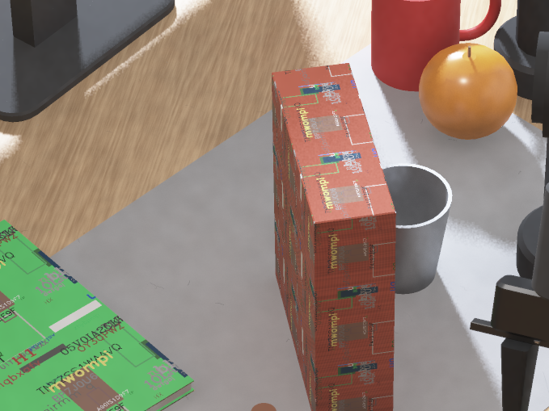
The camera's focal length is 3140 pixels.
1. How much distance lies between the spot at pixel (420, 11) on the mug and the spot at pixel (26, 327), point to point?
approx. 1.4 feet
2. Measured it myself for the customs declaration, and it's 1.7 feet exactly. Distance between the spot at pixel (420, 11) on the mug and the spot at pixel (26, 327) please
1.7 feet
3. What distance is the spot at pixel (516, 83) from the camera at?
approx. 10.1 feet
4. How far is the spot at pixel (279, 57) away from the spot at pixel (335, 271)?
approx. 1.8 feet
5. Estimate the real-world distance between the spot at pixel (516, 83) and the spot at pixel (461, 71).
approx. 0.2 feet
